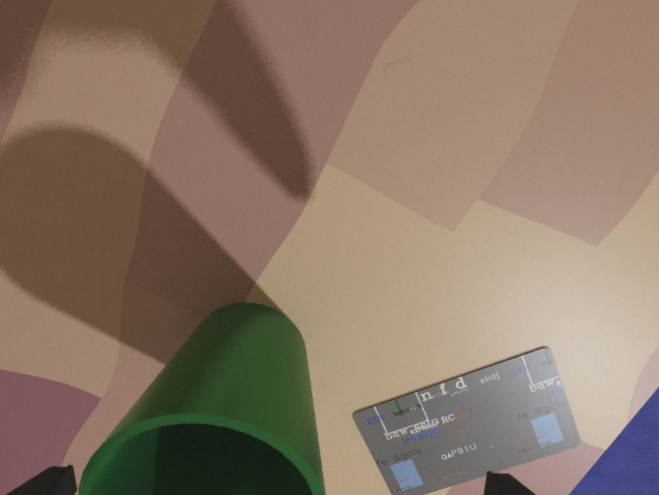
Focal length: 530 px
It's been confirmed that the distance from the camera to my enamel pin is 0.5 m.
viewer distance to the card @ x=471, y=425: 0.224 m
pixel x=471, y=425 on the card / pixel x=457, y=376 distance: 0.025 m
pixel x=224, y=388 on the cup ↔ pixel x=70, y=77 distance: 0.116 m
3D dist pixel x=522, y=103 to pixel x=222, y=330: 0.127 m
